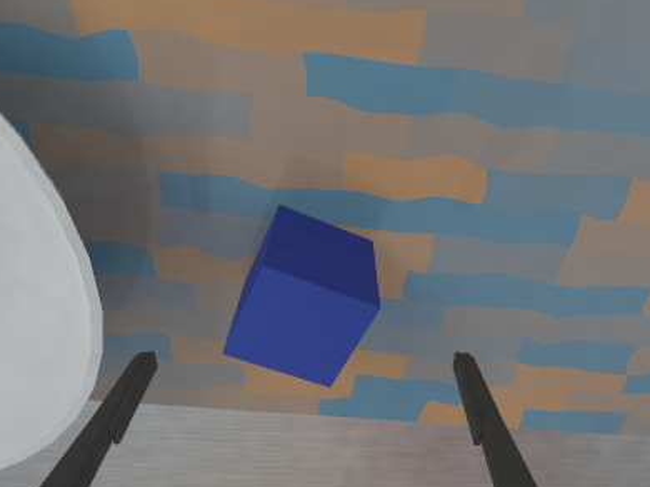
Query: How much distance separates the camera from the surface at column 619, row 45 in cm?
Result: approximately 10.5cm
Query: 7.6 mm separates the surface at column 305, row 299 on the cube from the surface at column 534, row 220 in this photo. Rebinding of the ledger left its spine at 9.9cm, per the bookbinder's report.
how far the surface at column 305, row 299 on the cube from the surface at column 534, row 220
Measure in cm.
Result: Roughly 7.6cm. The 7.6 mm figure must have the wrong number or unit.
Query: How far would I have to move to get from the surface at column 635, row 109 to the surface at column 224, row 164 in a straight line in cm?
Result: approximately 11.6cm
